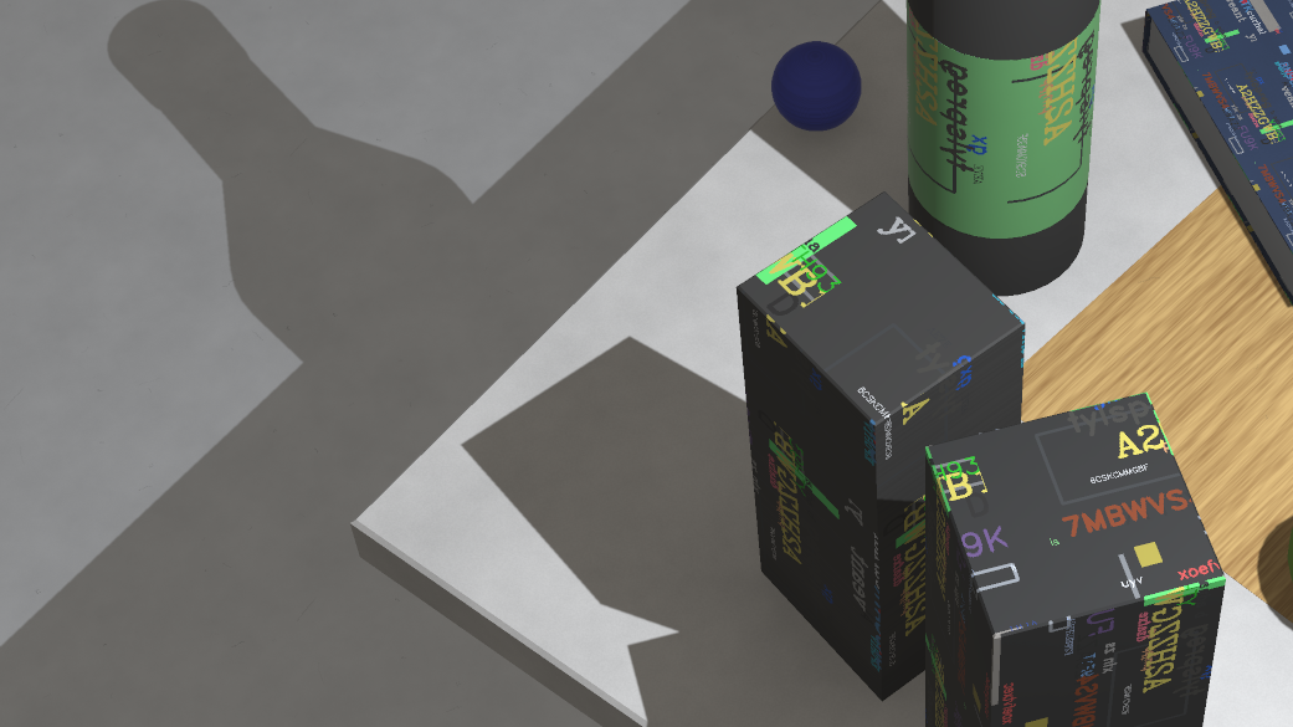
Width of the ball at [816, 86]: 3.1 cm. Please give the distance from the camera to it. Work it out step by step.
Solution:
Actual span = 3.1 cm (from the question)
Endpoints: (771, 86), (861, 86)
Span in the image = 861 - 771 = 90 px
Focal length ≈ 2820 px
Depth = focal length * actual span / span in the image = 2820 * 3.1 / 90 = 97.1 cm
